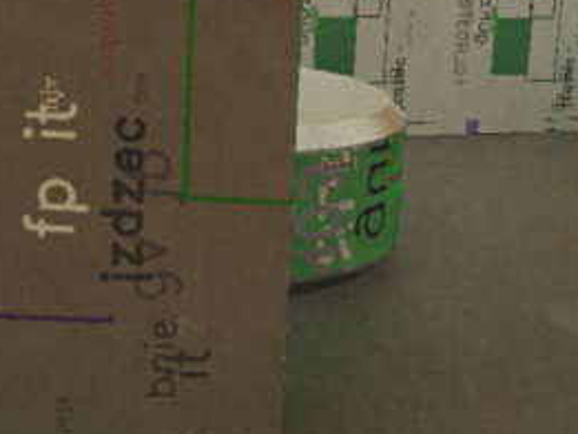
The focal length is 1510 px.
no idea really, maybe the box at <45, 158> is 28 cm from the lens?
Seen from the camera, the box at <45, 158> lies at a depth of 21.8 cm.
